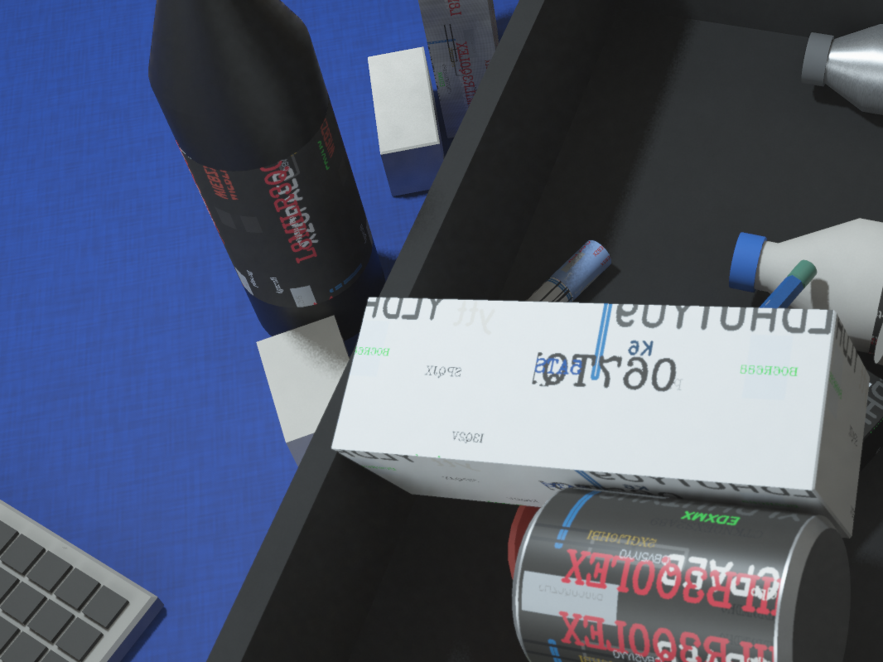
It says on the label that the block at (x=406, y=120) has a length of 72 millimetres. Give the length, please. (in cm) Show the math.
Physical size ≈ 7.2 cm (your figure)
There's nothing to calculate: the length is 7.2 cm.
